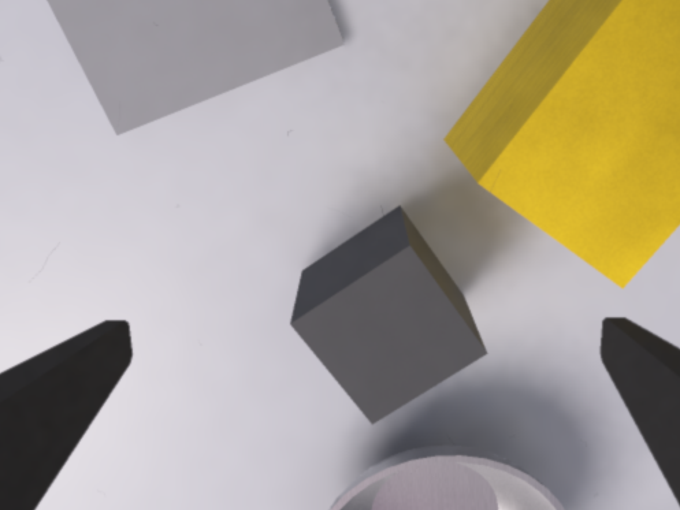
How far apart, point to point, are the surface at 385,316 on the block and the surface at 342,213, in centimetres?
5.3 centimetres

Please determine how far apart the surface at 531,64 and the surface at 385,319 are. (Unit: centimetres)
9.2 centimetres

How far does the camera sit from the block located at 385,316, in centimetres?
20.3 centimetres

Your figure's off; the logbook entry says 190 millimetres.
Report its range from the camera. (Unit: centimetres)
19 centimetres

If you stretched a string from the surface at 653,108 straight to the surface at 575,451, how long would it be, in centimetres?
16.4 centimetres

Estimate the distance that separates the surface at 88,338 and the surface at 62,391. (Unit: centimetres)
1.5 centimetres

